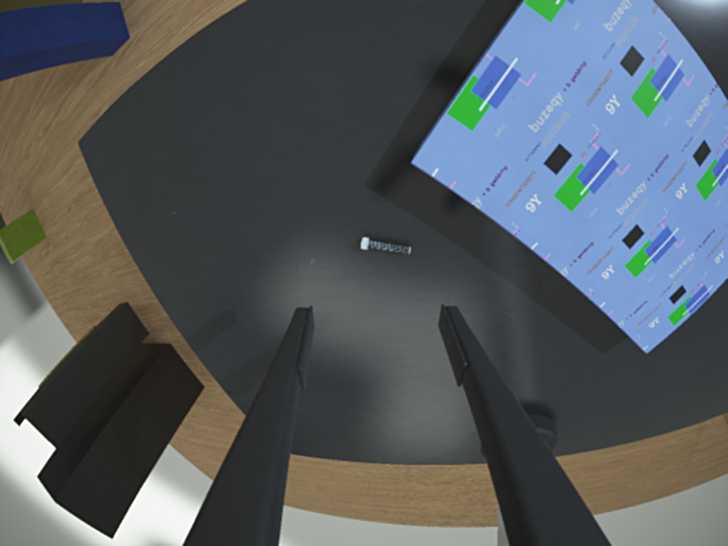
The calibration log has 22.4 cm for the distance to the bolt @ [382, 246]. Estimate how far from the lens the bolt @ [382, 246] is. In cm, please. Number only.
22.4
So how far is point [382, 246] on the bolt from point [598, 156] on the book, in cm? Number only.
14.7
